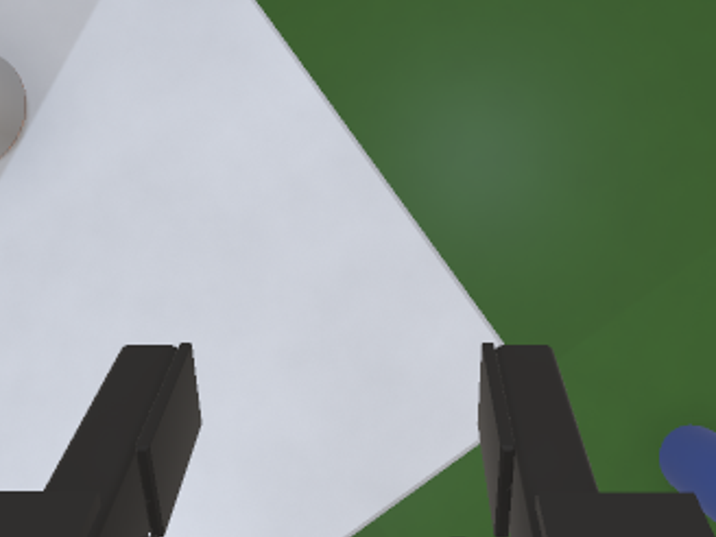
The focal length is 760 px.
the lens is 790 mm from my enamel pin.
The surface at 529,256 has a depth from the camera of 1081 mm.
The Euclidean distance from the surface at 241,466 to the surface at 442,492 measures 767 mm.
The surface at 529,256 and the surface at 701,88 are 348 mm apart.
